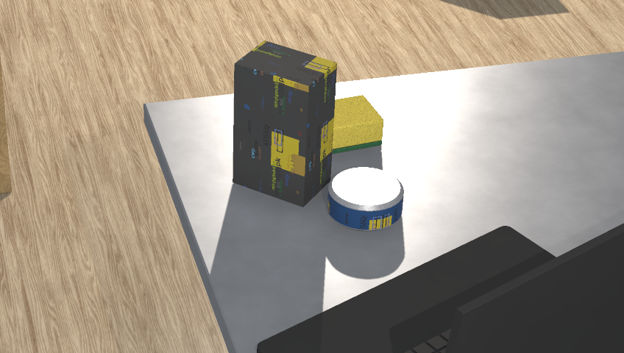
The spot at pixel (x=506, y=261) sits 1.61 meters from the camera.
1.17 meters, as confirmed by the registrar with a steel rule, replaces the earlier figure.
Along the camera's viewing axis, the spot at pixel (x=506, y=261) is 1.17 meters out.
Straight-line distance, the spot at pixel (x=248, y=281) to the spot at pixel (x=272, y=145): 0.13 meters.
